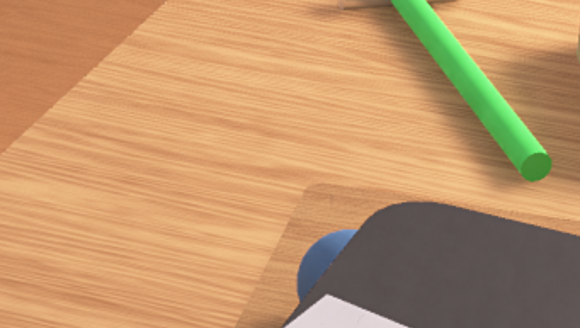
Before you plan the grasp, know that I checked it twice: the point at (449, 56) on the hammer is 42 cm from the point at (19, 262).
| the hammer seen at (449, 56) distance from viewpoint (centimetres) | 134 |
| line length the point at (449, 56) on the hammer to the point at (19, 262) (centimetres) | 42 |
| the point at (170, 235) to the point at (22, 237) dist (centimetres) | 10 |
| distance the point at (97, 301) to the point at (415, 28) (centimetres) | 46 |
